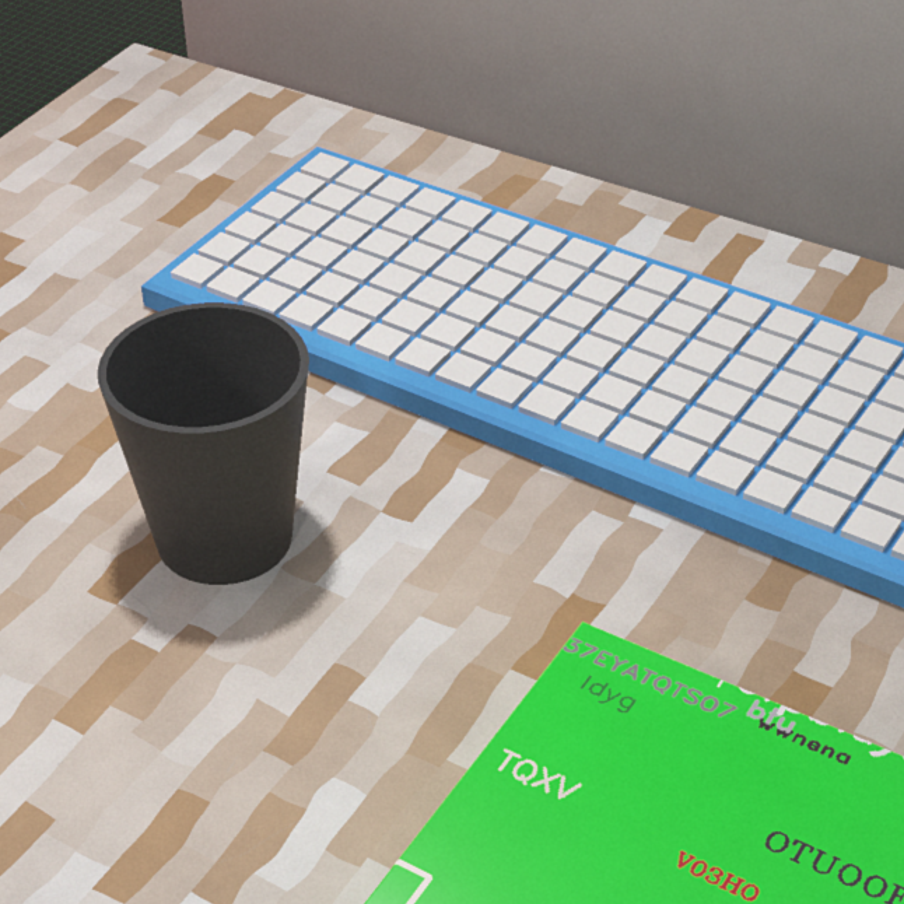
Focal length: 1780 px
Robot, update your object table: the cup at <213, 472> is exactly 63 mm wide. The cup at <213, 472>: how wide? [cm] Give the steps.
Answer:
Actual span ≈ 6.3 cm (from the question)
There's nothing to calculate: the width is 6.3 cm.
